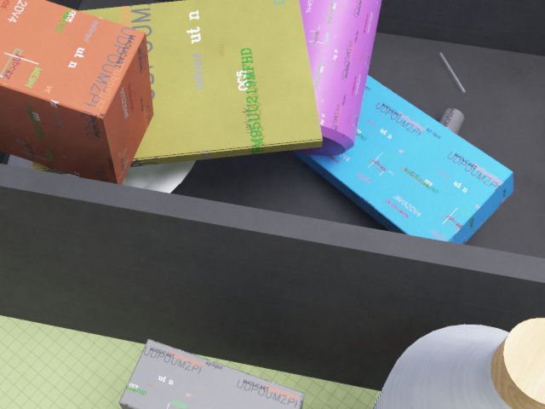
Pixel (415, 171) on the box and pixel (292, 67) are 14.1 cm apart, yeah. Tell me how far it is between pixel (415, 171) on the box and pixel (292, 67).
The stated value is 14.1 cm.
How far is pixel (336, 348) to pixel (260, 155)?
I get 23.4 cm.
